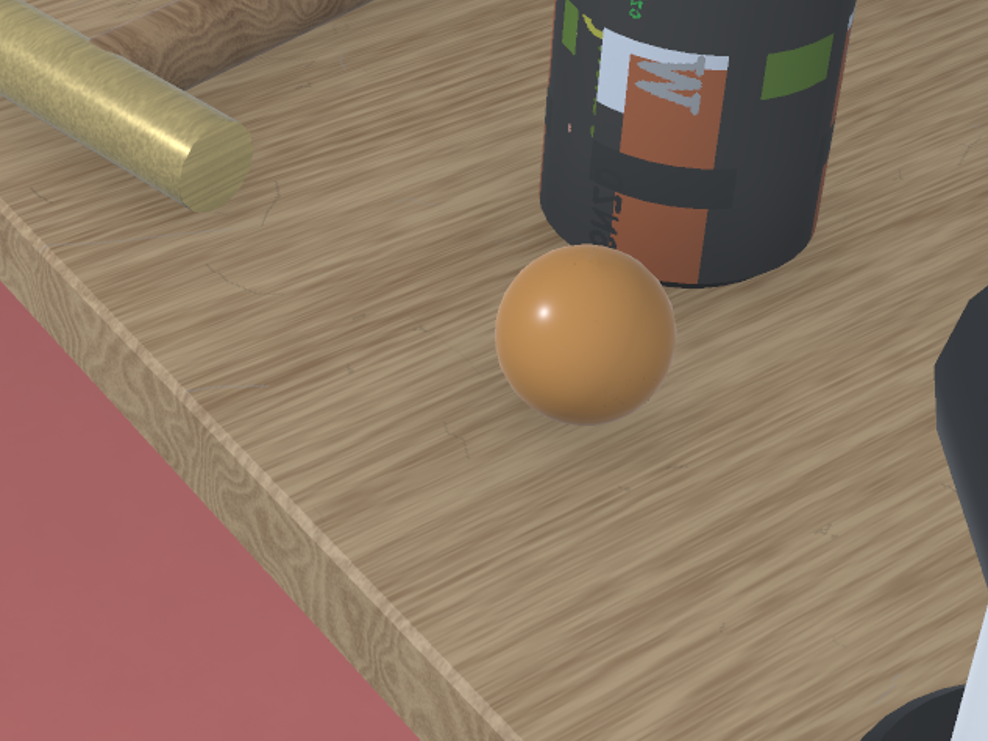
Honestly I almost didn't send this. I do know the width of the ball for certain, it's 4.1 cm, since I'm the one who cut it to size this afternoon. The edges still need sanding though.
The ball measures 4.1 cm across.
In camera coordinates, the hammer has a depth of 60.3 cm.
